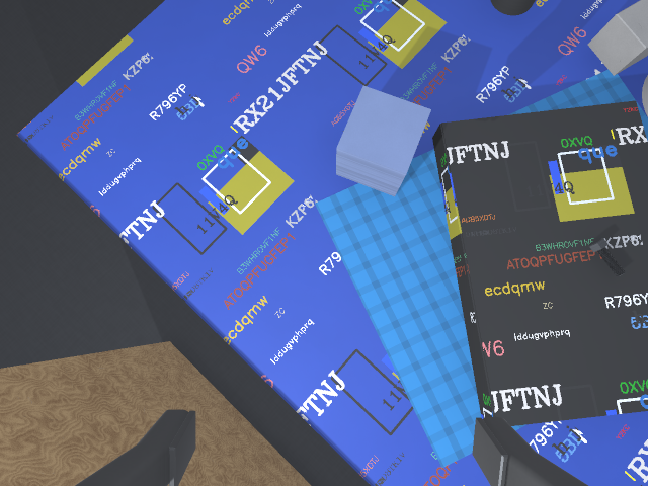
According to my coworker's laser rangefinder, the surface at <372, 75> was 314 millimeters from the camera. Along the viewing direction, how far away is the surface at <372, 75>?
314 millimeters from the camera.
